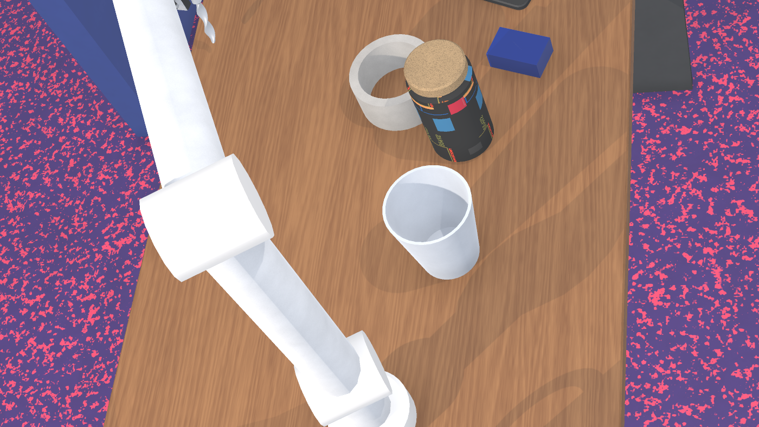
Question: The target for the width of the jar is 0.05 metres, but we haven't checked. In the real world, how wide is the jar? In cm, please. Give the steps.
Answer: Distance ≈ 126.1 cm
Edge pixels: (418, 112), (479, 88)
Size in the image = sqrt((479 - 418)^2 + (112 - 88)^2) = 66 px
Focal length ≈ 1250 px
True size = distance * size in the image / focal length = 126.1 * 66 / 1250 = 6.7 cm
